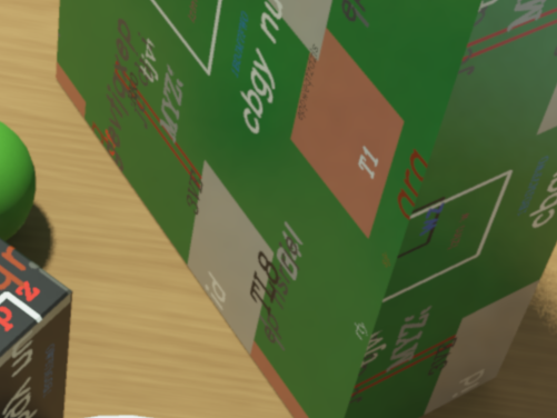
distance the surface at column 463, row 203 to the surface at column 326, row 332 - 6.9 centimetres
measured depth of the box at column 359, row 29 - 36.7 centimetres
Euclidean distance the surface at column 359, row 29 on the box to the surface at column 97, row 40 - 15.7 centimetres
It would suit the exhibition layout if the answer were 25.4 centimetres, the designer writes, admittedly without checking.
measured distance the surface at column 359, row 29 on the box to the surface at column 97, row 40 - 15.7 centimetres
